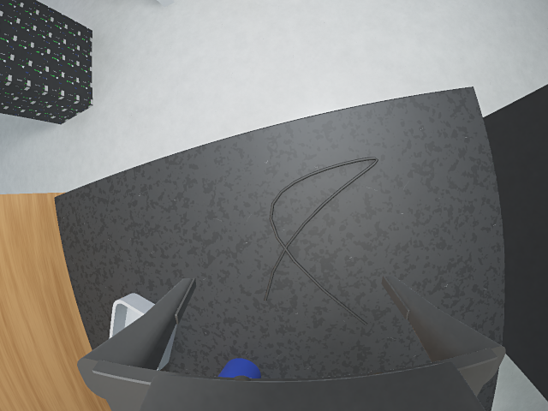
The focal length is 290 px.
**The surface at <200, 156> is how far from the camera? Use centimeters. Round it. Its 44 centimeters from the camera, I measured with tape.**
44 centimeters.

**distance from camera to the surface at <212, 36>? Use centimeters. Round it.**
~123 centimeters.

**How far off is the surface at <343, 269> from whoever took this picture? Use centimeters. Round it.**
~40 centimeters.

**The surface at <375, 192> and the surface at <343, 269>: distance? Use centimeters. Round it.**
~12 centimeters.

